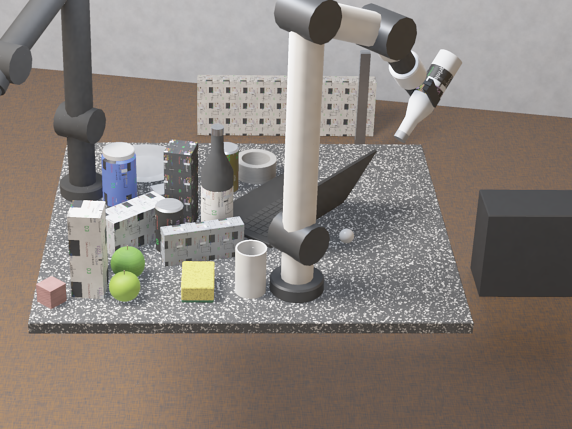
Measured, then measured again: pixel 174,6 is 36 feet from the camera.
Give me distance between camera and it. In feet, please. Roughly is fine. 36 feet
